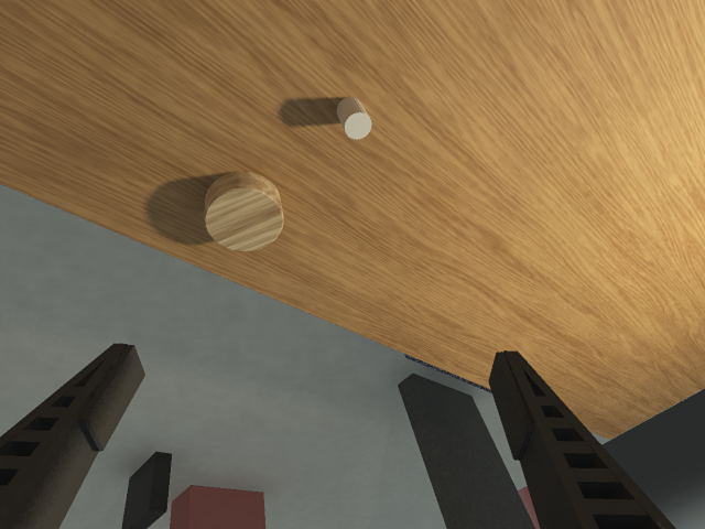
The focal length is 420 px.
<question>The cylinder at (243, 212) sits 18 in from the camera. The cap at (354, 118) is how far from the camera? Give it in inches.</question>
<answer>16.2 in</answer>
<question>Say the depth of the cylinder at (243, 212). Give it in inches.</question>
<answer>18 in</answer>
